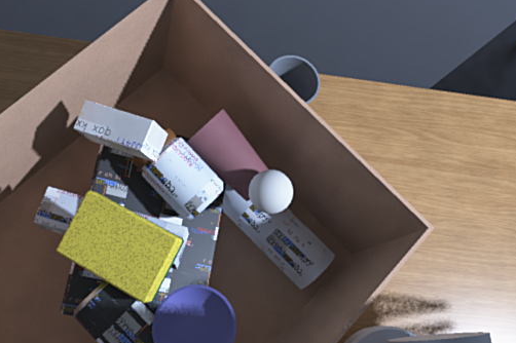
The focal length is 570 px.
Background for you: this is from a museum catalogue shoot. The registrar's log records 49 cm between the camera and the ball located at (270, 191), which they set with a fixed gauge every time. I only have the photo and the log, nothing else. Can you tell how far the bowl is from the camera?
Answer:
The bowl has a depth from the camera of 46.2 cm.
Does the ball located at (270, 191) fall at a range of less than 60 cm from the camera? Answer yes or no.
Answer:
yes
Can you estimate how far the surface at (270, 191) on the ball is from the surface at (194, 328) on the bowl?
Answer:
The 3D distance between the surface at (194, 328) on the bowl and the surface at (270, 191) on the ball comes to 13.1 cm.
